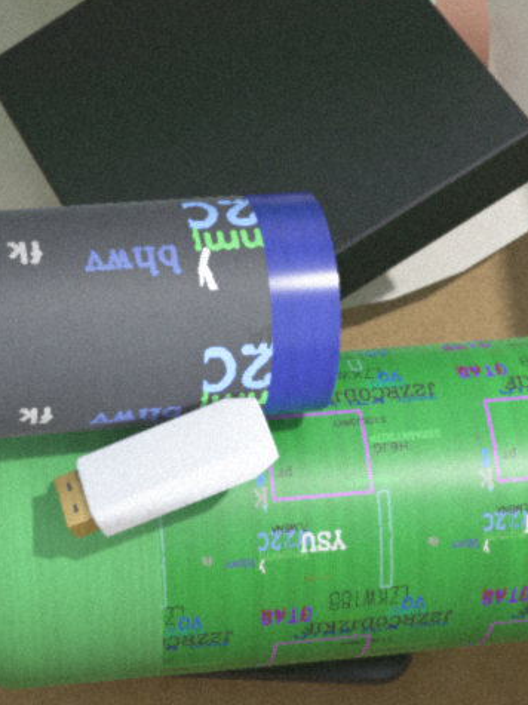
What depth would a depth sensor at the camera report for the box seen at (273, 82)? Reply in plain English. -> Along the camera's viewing axis, the box seen at (273, 82) is 48.5 centimetres out.
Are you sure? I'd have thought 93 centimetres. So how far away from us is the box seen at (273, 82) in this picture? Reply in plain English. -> The box seen at (273, 82) is at a depth of 48.5 centimetres.
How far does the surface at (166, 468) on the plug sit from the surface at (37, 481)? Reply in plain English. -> The straight-line distance between the surface at (166, 468) on the plug and the surface at (37, 481) is 3.6 centimetres.
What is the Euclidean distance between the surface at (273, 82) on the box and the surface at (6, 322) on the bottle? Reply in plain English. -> Between the surface at (273, 82) on the box and the surface at (6, 322) on the bottle, the distance is 14.4 centimetres.
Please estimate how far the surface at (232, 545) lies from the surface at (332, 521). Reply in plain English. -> The vector from the surface at (232, 545) to the surface at (332, 521) has a length of 2.4 centimetres.
